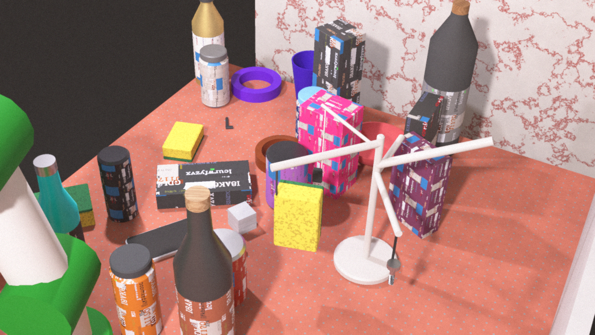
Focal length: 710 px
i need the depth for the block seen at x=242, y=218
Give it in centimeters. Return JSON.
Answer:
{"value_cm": 119.7}
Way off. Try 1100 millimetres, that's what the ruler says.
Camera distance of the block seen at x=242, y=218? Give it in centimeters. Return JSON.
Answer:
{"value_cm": 110}
